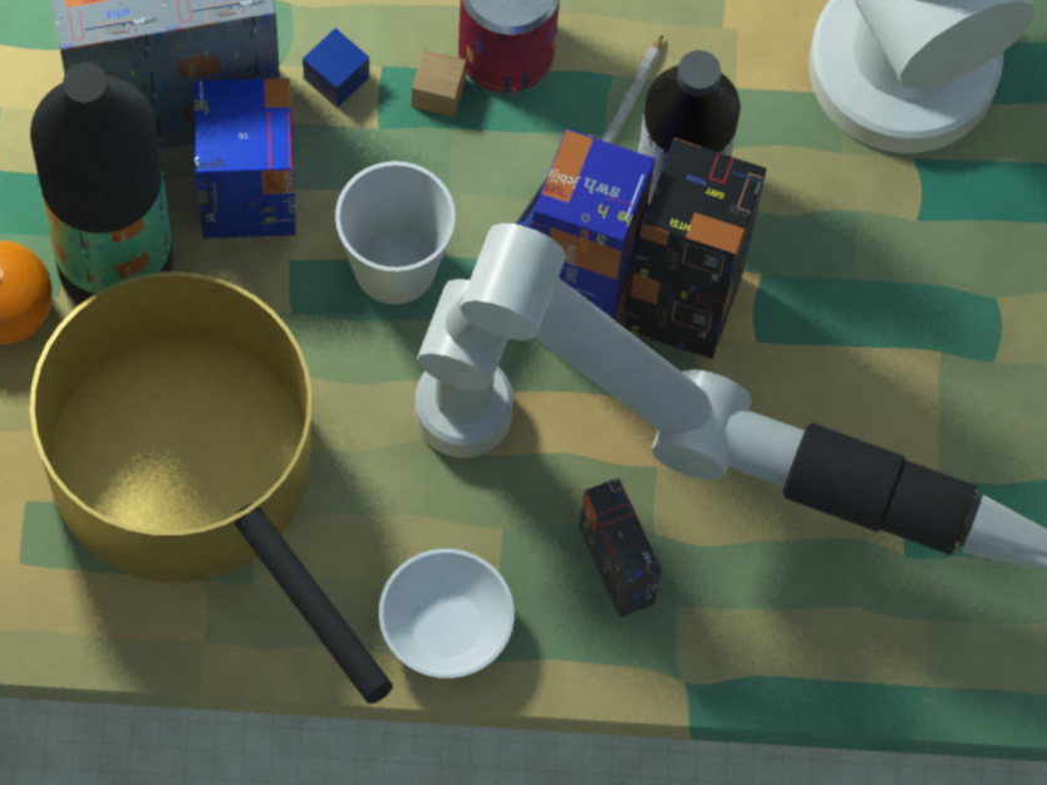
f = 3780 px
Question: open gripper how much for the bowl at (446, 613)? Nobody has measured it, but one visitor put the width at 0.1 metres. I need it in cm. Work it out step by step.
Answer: Depth ≈ 271.6 cm
Opposite edges: (379, 613), (512, 613)
Size in the image = 512 − 379 = 133 px
Real size = depth × size in the image / focal length = 271.6 × 133 / 3780 = 9.6 cm
